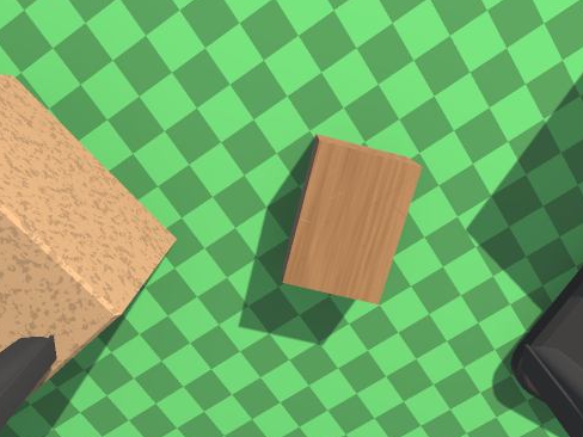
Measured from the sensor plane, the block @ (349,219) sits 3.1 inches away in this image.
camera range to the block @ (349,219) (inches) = 3.1
